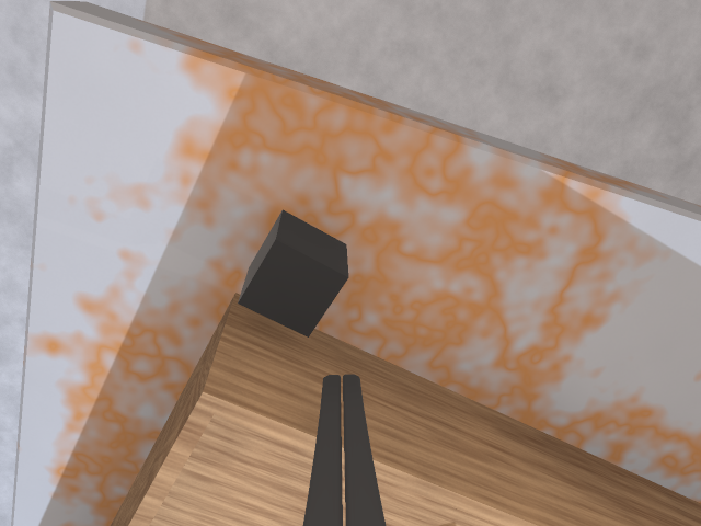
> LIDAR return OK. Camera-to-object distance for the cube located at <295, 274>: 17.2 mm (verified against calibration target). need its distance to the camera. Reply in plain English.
Roughly 17.2cm. The 17.2 mm figure must have the wrong number or unit.
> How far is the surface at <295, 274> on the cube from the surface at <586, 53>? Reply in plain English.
That's roughly 91.5cm.
